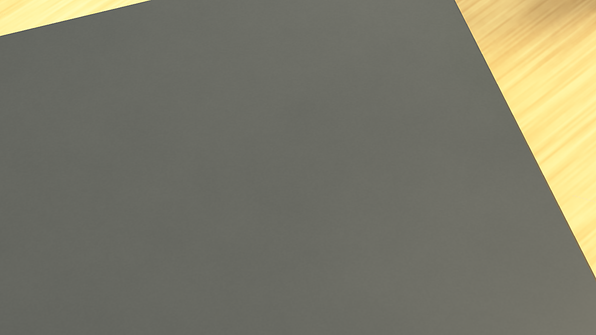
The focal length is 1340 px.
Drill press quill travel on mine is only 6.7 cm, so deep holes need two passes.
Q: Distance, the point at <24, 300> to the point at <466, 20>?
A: 17.8 cm
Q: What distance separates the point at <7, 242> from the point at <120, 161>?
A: 3.8 cm
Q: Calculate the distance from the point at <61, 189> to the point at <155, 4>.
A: 7.1 cm
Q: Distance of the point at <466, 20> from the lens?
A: 43.9 cm
